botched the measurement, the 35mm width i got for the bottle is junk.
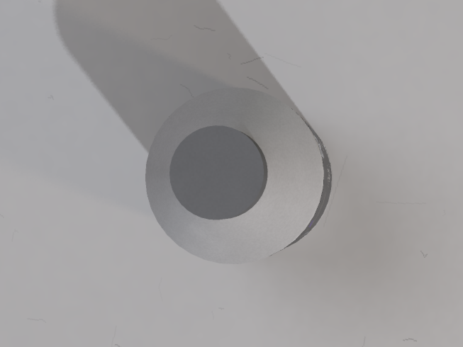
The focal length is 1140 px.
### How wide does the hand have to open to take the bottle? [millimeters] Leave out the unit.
63

